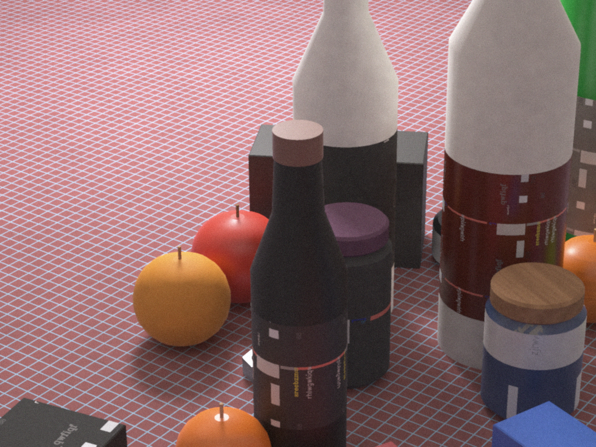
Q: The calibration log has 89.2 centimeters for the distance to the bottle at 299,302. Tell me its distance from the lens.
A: 89.2 centimeters.
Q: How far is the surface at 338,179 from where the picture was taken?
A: The camera is 106.2 centimeters from the surface at 338,179.
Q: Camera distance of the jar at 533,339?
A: That's 96.9 centimeters.
